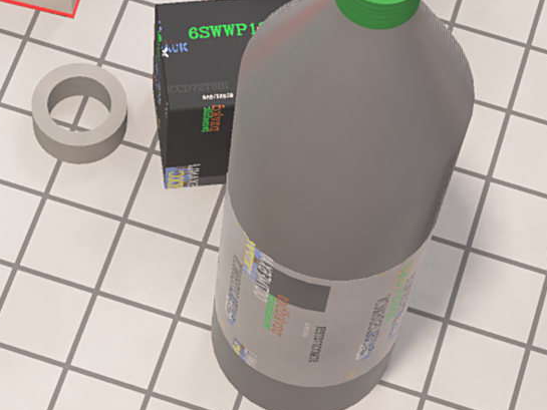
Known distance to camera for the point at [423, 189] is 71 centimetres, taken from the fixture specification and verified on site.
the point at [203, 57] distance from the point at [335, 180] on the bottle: 22 centimetres
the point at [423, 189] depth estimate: 71 centimetres
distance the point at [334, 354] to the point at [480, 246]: 15 centimetres
